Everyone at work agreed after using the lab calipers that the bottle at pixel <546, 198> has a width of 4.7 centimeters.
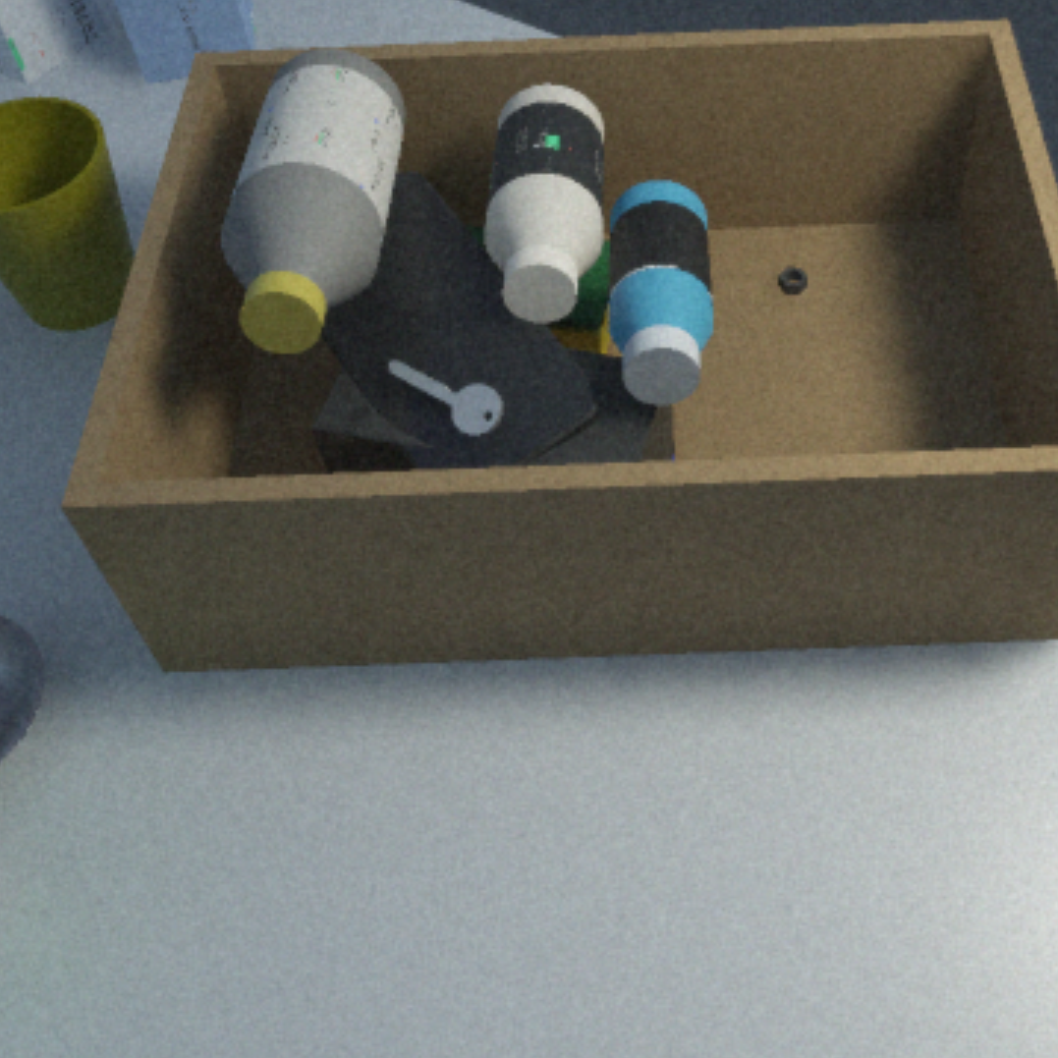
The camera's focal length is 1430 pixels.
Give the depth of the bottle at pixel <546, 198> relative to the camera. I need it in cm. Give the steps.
Actual size = 4.7 cm (as stated)
Edges: (491, 198), (603, 210)
Size in pixels = sqrt((603 - 491)^2 + (210 - 198)^2) = 113 px
Depth = focal length * actual size / size in pixels = 1430 * 4.7 / 113 = 59.5 cm
